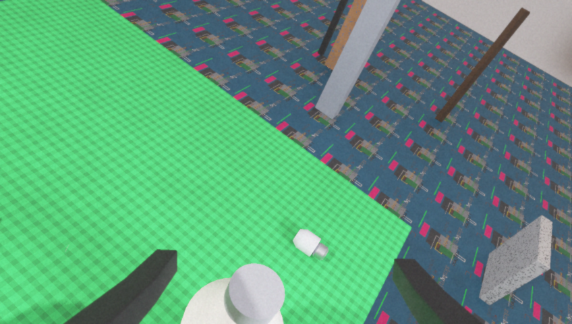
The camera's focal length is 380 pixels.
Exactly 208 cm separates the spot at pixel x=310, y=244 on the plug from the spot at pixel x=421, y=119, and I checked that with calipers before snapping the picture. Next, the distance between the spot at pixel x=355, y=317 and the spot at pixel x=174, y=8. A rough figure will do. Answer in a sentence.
The vector from the spot at pixel x=355, y=317 to the spot at pixel x=174, y=8 has a length of 225 cm.
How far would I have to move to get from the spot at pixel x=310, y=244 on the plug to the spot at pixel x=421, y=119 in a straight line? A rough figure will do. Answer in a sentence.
A string stretched from the spot at pixel x=310, y=244 on the plug to the spot at pixel x=421, y=119 would measure 208 cm.
